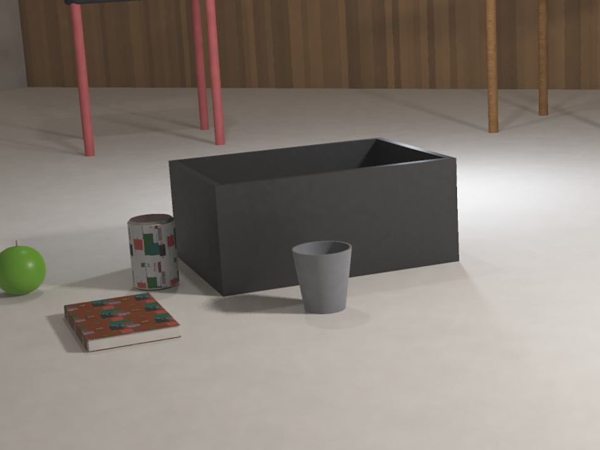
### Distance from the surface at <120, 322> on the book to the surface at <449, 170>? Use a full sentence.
Between the surface at <120, 322> on the book and the surface at <449, 170>, the distance is 0.59m.

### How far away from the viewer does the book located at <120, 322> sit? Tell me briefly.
The book located at <120, 322> sits 1.55m from the camera.

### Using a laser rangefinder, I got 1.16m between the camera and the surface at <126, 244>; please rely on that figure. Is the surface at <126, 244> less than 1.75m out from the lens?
Yes

